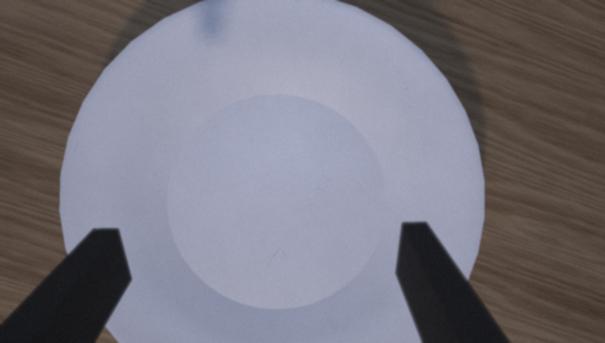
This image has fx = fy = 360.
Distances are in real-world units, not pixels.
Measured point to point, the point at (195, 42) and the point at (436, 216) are 14 cm apart.
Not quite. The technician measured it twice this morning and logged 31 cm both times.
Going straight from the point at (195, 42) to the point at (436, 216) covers 31 cm.
